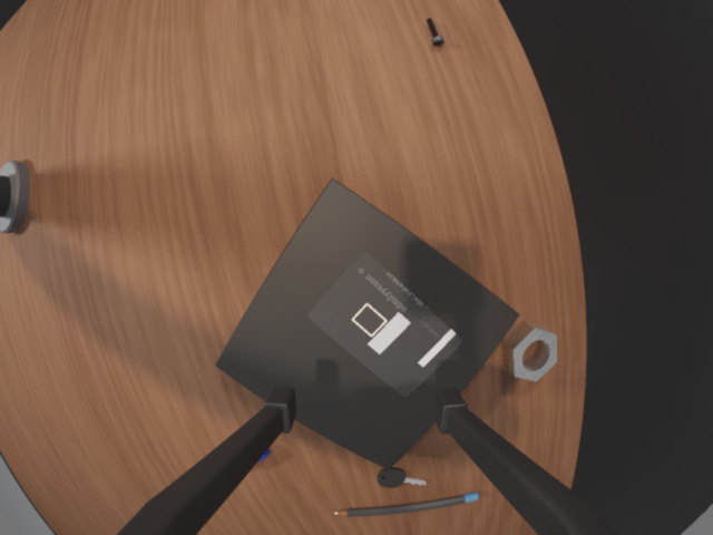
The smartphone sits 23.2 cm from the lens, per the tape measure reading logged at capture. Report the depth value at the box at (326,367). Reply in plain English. 19.3 cm, roughly.
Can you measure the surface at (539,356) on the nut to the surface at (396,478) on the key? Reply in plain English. Just about 15.9 cm.
